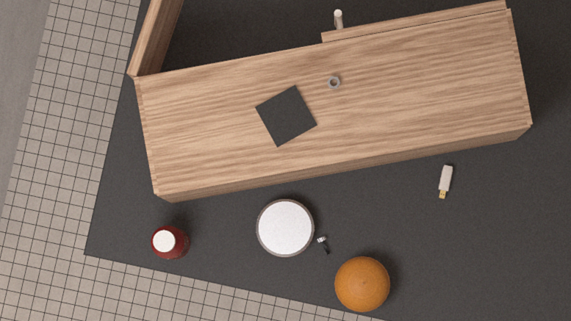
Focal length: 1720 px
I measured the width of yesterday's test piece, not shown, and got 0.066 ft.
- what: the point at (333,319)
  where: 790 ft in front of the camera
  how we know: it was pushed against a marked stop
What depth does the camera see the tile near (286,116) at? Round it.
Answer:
~8 ft
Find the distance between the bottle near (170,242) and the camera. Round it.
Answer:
~8 ft
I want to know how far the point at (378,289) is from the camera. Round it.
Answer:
~8 ft
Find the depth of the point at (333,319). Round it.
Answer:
About 11 ft, going by the photo. Is 790 ft a typo?
